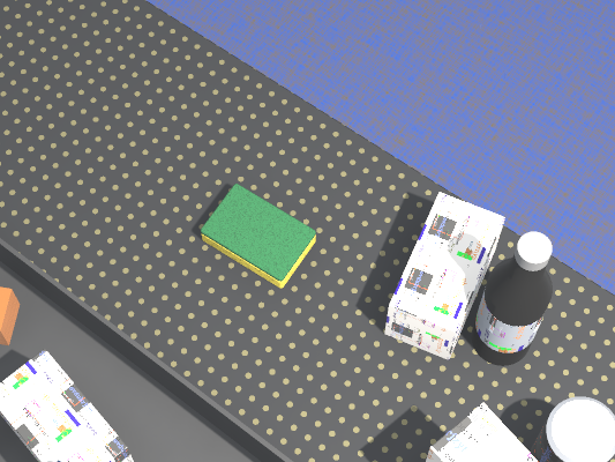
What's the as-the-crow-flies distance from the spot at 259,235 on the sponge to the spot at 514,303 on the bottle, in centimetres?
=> Around 30cm.
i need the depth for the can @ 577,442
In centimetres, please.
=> Around 127cm.
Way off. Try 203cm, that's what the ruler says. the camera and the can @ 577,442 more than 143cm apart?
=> Yes.
